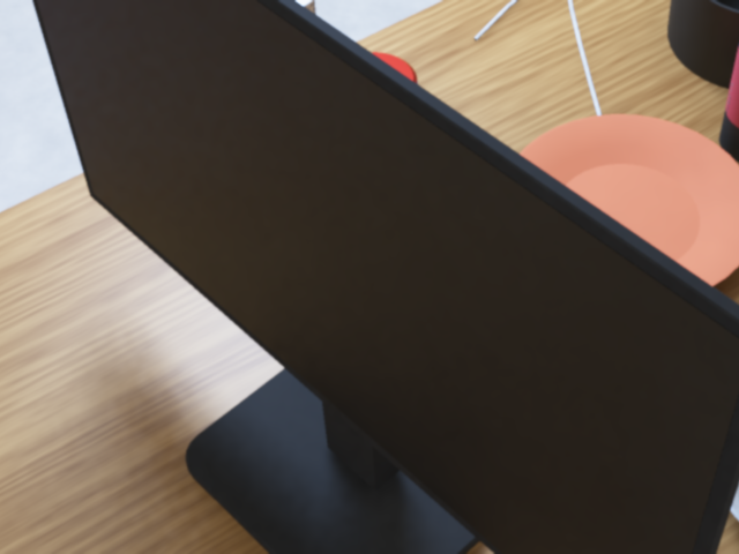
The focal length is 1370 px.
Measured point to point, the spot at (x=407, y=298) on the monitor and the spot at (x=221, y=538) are 33.9 centimetres apart.
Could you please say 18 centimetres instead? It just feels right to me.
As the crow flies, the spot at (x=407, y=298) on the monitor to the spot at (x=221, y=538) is 33.9 centimetres.
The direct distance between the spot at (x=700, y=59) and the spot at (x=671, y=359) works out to 76.4 centimetres.
